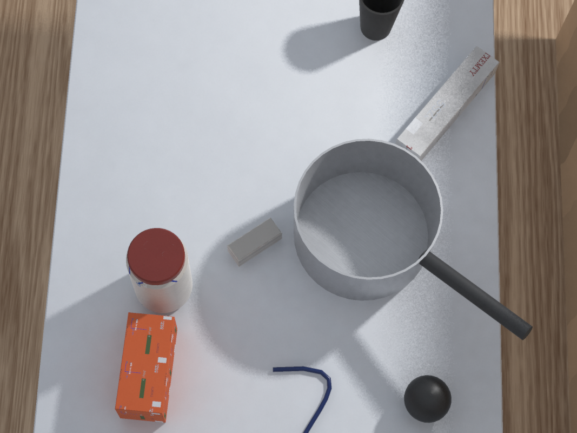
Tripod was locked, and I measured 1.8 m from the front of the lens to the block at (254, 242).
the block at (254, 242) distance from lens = 1.8 m
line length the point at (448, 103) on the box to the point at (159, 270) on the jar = 0.5 m
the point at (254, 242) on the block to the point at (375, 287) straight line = 0.2 m
